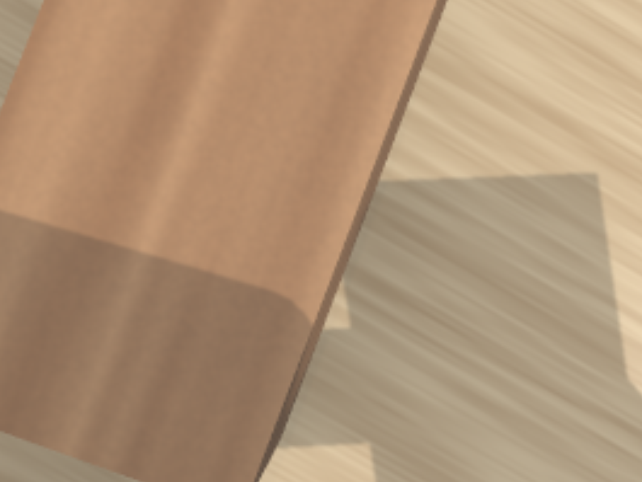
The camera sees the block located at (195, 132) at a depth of 7.6 centimeters.
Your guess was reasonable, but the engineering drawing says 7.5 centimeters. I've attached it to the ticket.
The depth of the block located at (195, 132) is 7.5 centimeters.
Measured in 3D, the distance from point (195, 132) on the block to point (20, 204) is 1.5 centimeters.
